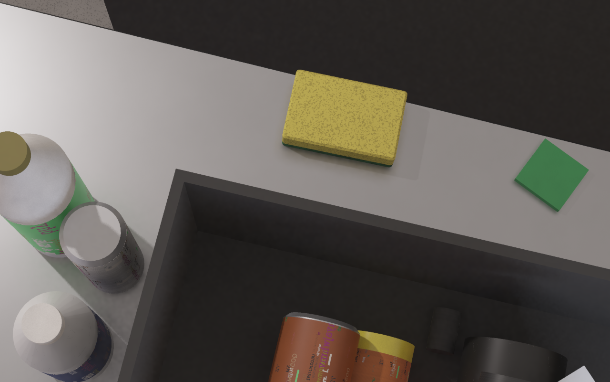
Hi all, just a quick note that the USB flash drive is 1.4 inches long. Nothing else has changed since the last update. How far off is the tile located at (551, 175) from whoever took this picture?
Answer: approx. 38.9 inches
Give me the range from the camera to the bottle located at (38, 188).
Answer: approx. 31.3 inches
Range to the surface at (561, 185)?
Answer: approx. 38.8 inches
